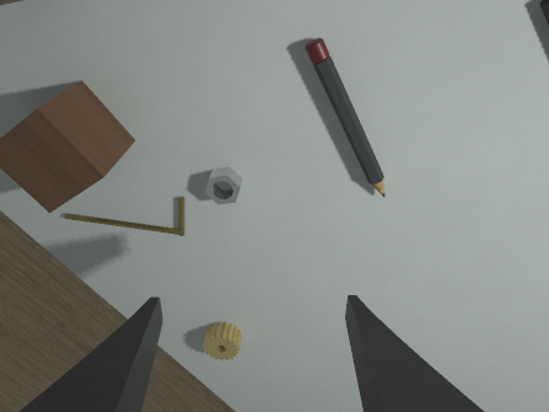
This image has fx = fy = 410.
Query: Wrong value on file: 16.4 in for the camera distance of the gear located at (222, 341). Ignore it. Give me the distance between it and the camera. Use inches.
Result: 12.4
